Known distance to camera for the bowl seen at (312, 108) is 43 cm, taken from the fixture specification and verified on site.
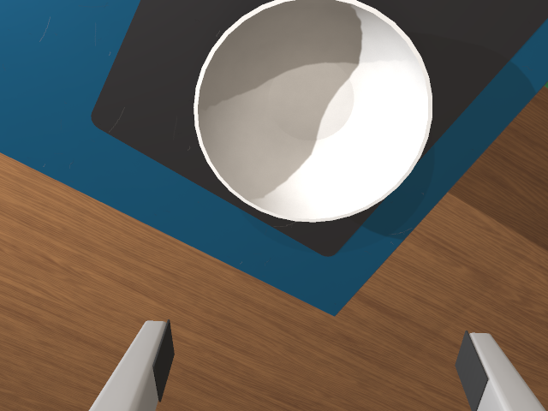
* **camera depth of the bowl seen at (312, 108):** 43 cm.
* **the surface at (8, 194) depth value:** 154 cm.
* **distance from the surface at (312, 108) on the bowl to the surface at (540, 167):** 119 cm.
